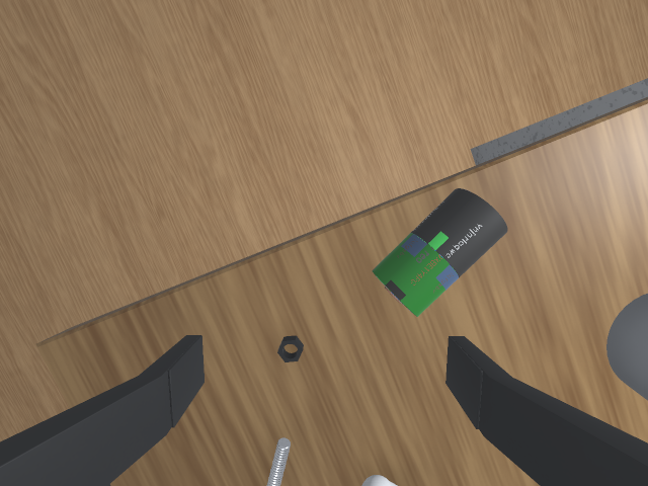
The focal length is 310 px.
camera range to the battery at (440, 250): 5.6 inches
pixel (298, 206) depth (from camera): 37.7 inches
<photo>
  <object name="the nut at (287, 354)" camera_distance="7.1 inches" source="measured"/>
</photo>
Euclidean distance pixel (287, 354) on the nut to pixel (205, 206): 34.5 inches
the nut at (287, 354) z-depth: 7.1 inches
